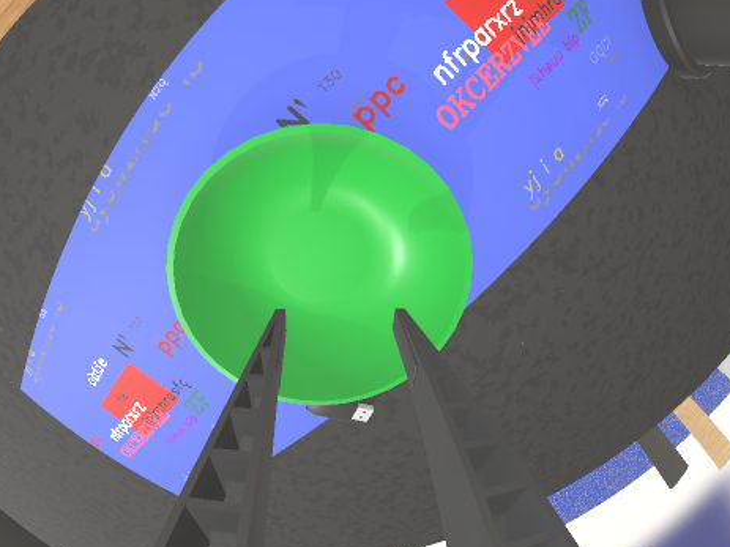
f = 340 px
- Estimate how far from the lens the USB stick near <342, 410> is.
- about 20.6 centimetres
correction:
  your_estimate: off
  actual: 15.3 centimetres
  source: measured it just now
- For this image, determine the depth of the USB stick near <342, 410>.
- 15.3 centimetres
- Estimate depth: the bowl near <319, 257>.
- about 12.3 centimetres
